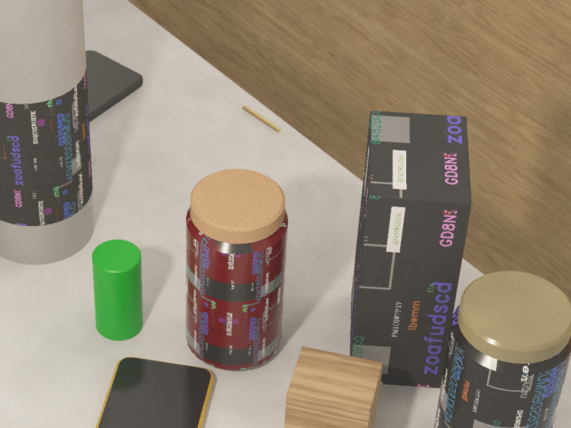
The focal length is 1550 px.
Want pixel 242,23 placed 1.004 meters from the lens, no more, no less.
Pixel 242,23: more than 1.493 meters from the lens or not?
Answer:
Yes.
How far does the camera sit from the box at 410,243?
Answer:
1.019 meters, roughly.
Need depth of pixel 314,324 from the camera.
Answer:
I'd say 1.152 meters.
